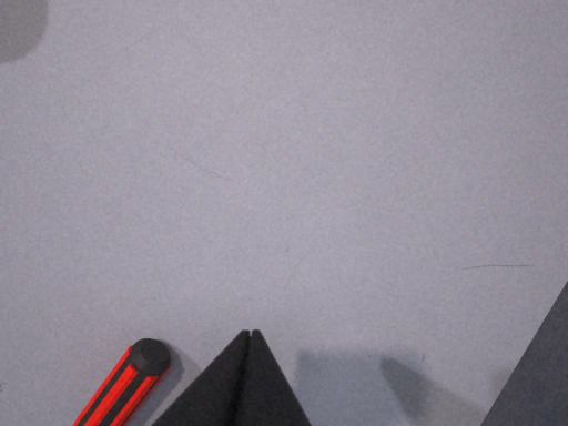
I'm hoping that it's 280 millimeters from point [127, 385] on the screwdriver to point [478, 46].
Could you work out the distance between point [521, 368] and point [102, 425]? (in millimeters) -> 1146
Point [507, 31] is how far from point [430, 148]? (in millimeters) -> 57
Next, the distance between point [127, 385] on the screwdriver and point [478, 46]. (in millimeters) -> 227
